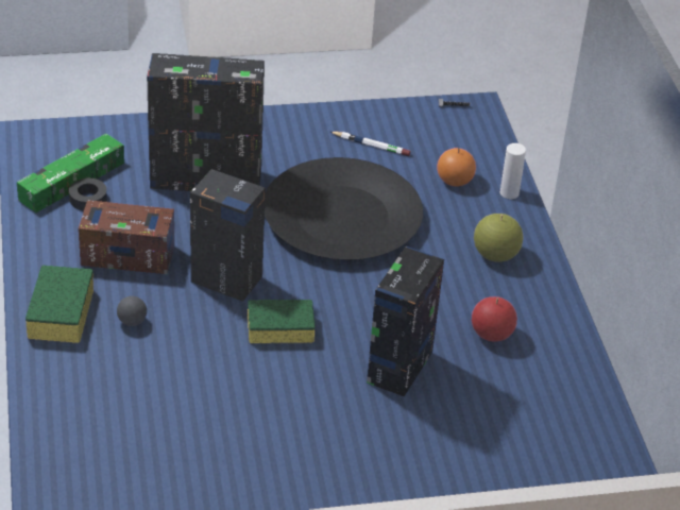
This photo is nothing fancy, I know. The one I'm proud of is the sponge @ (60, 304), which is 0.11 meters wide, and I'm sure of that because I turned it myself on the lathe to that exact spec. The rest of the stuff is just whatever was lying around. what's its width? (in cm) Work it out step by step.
True size = 11.0 cm (from the question)
There's nothing to calculate: the width is 11.0 cm.
